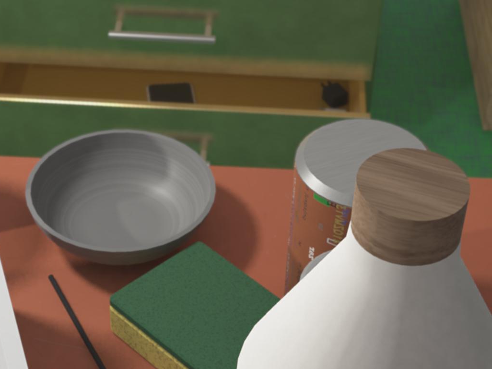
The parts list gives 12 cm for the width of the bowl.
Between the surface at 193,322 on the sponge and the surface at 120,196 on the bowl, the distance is 15 cm.
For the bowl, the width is 12 cm.
